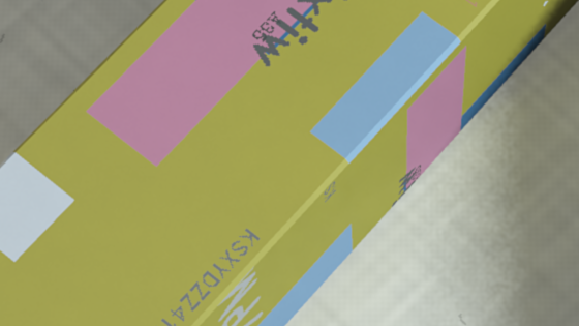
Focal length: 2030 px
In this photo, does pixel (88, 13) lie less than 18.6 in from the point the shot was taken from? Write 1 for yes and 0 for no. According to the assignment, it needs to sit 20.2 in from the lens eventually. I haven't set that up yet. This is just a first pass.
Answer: 1.
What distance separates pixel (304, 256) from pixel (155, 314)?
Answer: 1.3 in.
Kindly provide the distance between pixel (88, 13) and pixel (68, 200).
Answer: 2.7 in.
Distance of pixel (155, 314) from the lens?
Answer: 12.9 in.
